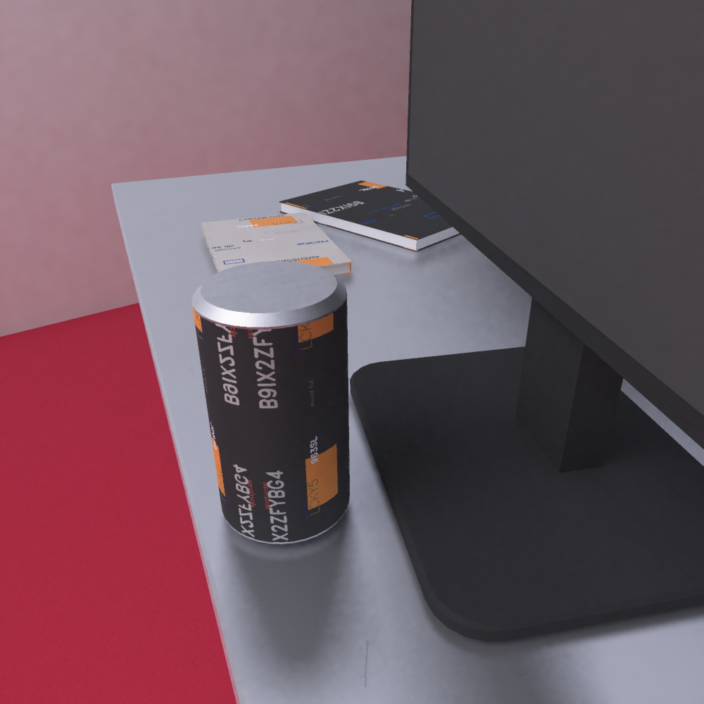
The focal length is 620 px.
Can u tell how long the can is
Approximately 13.2 cm.

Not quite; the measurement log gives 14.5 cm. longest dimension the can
14.5 cm.

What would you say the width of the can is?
Approximately 6.9 cm.

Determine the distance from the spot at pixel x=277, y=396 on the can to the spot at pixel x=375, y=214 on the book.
Approximately 57.2 cm.

